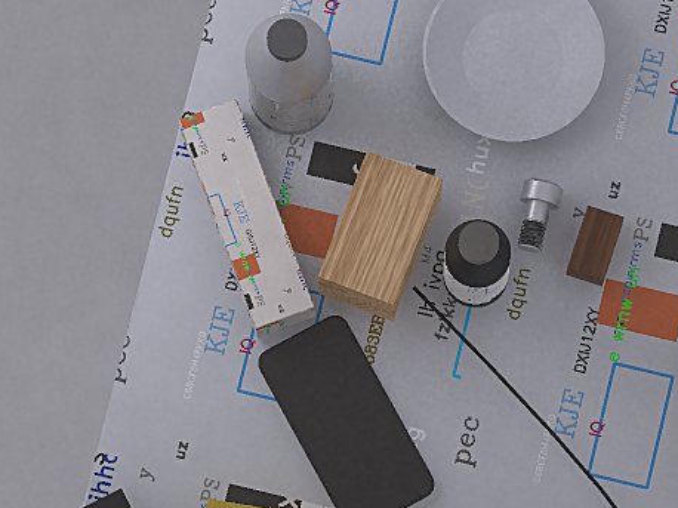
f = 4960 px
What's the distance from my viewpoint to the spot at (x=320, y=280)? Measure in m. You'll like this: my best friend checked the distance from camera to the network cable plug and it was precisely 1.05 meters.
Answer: 3.76 meters
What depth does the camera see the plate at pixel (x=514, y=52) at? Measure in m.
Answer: 3.85 meters
